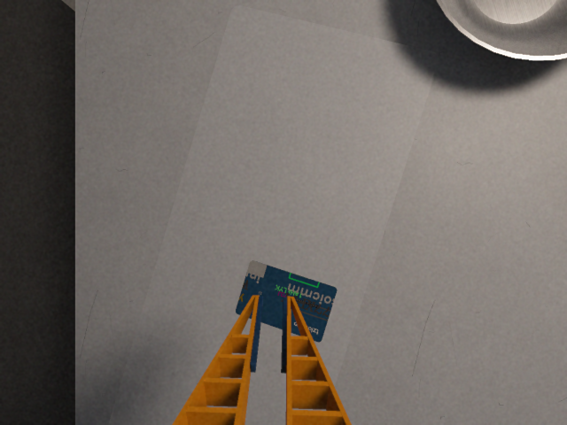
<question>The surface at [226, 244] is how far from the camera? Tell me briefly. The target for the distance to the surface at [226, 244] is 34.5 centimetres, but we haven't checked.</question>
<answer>Maybe 29.8 centimetres.</answer>
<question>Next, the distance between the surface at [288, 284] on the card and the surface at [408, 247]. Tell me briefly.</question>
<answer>Estimated: 11.5 centimetres.</answer>
